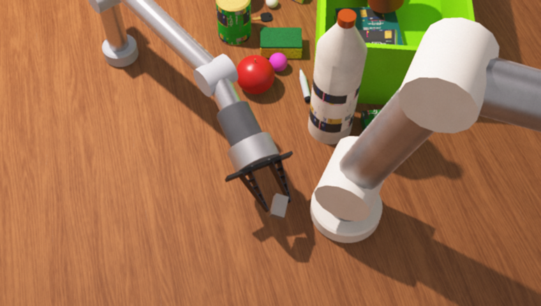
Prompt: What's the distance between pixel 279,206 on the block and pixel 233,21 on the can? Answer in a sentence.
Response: The 3D distance between pixel 279,206 on the block and pixel 233,21 on the can comes to 0.467 metres.

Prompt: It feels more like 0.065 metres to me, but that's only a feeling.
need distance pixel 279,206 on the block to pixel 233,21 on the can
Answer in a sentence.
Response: The vector from pixel 279,206 on the block to pixel 233,21 on the can has a length of 0.467 metres.

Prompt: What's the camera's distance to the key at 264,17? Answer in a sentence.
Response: The distance between the lens and the key at 264,17 is 1.462 metres.

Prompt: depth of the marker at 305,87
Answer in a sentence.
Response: The camera is separated from the marker at 305,87 by 1.336 metres.

